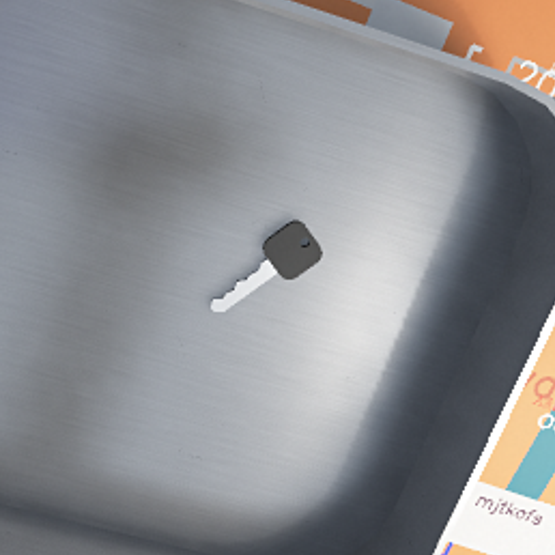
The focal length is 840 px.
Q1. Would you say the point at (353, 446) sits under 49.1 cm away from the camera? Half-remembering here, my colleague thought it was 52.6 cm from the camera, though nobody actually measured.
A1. yes

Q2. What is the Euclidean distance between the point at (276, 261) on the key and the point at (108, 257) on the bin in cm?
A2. 7.1

